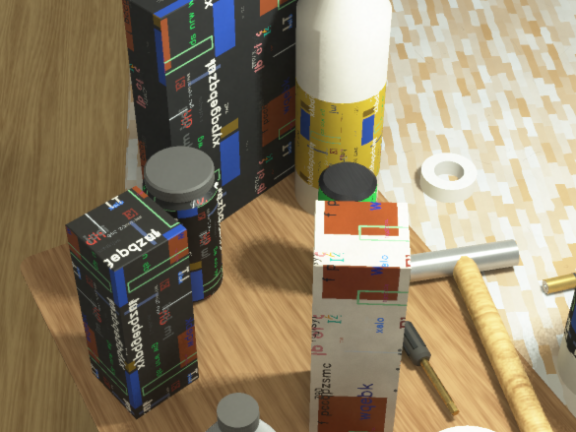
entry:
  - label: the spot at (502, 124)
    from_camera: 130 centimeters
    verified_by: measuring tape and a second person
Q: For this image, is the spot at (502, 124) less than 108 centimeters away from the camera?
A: no
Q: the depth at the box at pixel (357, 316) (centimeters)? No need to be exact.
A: 88 centimeters
